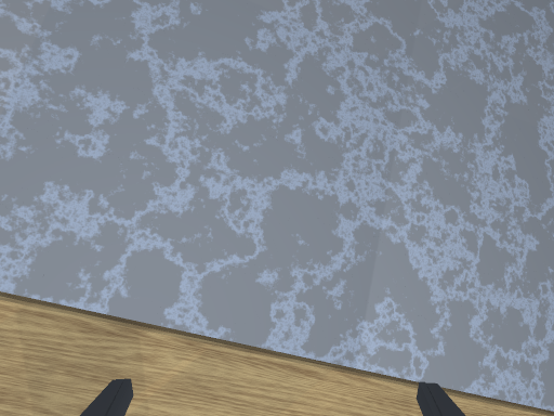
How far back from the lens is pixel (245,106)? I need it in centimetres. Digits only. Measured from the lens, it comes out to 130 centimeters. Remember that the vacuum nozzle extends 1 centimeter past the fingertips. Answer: 130
